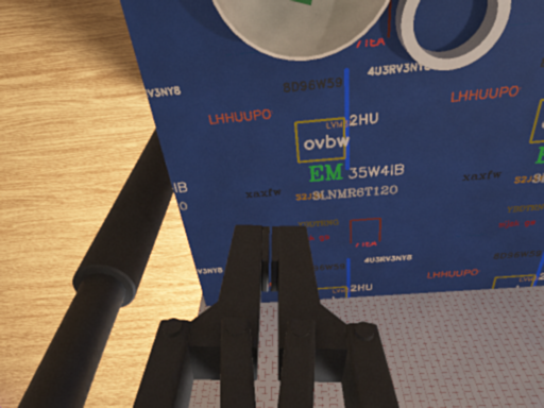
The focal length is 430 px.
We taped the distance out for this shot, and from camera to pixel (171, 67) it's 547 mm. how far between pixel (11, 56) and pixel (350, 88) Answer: 1257 mm
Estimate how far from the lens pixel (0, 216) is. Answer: 1720 mm
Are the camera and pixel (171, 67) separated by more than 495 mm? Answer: yes
